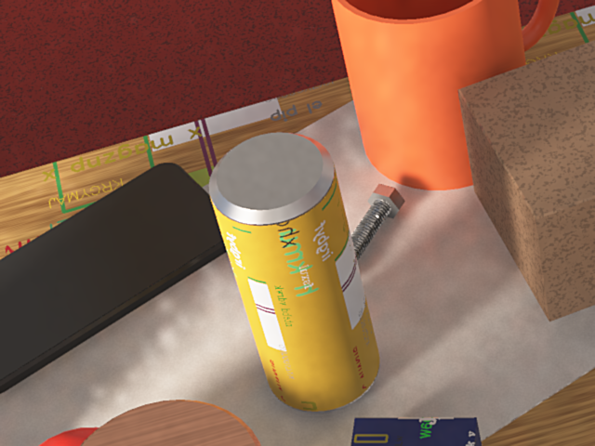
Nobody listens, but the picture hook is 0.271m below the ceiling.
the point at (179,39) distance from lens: 2.19m
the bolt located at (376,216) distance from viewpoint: 0.92m
